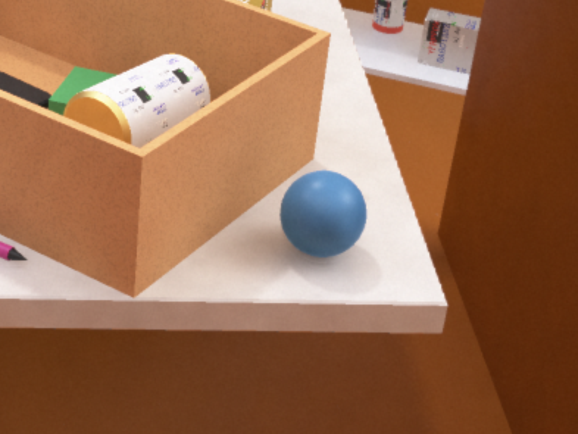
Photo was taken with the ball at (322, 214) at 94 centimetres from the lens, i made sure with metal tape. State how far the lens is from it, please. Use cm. 94
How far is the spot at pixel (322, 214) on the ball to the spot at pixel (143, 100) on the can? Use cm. 15.5
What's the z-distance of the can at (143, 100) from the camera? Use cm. 98.2
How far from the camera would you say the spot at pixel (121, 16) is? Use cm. 112.3
